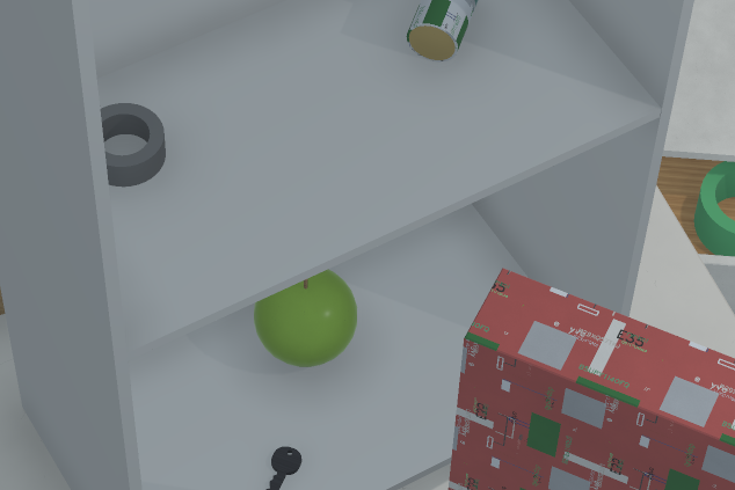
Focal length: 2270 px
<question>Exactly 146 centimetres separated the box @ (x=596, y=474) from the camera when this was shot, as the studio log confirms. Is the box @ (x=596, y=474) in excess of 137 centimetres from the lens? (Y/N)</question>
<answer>Y</answer>
